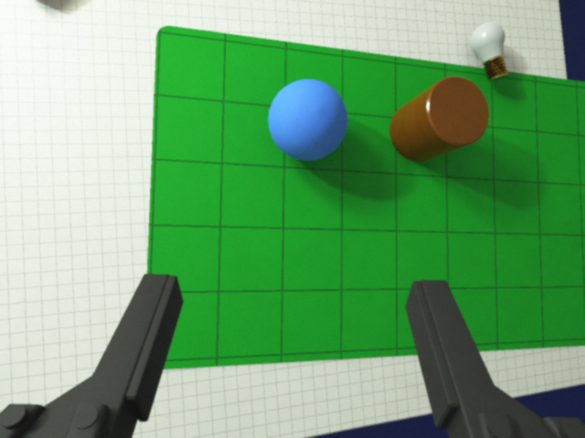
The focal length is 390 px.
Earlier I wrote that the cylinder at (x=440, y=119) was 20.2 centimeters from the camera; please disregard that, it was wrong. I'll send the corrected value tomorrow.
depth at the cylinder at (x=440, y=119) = 27.1 centimeters
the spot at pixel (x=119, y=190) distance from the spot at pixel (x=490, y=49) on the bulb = 32 centimeters
